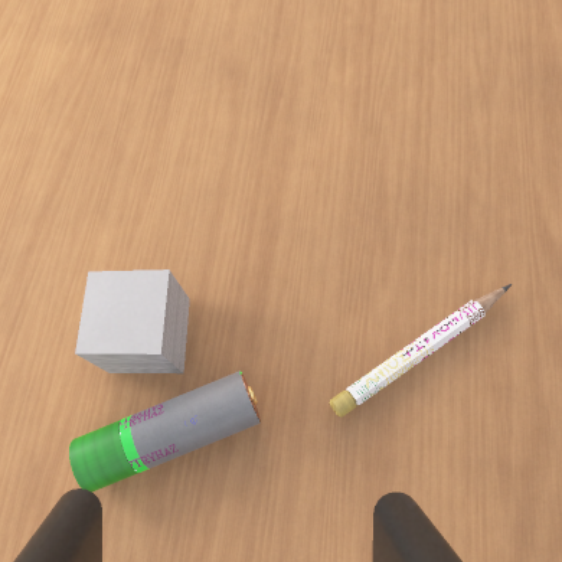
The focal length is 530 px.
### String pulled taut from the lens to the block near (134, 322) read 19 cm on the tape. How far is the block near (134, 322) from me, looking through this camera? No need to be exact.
19 cm.

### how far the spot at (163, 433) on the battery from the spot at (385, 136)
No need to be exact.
16 cm.

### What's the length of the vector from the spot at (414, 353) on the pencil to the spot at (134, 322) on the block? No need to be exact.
10 cm.

